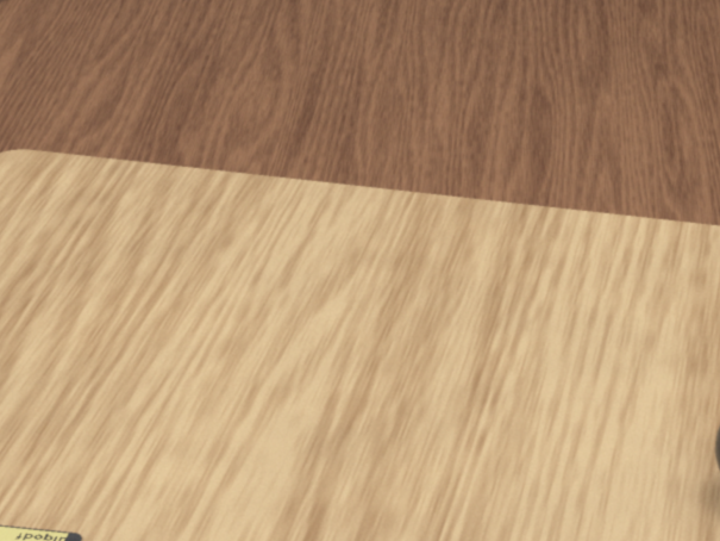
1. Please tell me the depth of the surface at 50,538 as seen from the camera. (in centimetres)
approx. 80.1 centimeters
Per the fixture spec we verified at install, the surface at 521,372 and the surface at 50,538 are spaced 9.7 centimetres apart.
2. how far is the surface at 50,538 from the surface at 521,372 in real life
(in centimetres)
9.7 centimeters
